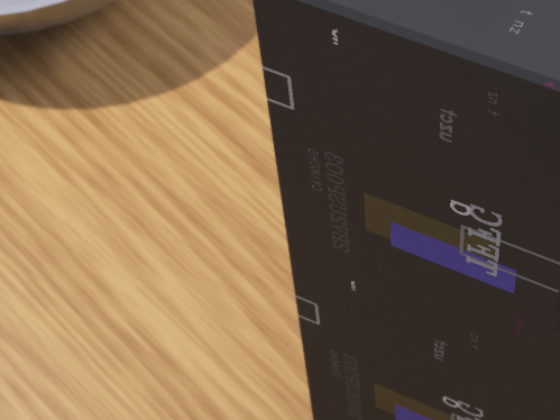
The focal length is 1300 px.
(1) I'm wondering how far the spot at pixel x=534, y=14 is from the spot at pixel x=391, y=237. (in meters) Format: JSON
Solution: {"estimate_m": 0.046}
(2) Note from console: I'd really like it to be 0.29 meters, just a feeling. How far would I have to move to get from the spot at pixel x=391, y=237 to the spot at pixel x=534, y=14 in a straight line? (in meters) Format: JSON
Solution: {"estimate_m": 0.046}
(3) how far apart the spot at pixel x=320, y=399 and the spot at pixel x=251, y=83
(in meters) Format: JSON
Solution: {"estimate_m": 0.189}
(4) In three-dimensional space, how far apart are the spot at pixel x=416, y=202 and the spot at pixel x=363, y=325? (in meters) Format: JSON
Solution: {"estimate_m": 0.041}
